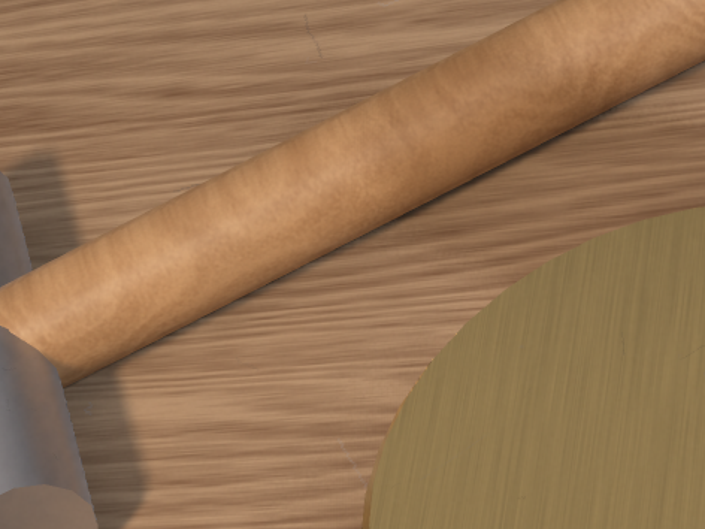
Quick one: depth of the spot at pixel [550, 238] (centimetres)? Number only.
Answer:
59.9
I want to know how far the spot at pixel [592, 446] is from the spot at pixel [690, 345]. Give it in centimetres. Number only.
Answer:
1.8
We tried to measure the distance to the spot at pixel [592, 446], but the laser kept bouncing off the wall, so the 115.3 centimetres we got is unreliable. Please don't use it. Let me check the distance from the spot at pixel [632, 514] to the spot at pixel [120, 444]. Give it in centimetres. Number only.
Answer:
26.9
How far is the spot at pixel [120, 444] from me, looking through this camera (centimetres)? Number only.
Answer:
61
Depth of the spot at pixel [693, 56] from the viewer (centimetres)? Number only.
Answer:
60.4
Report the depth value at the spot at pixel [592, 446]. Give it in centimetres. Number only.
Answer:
36.3
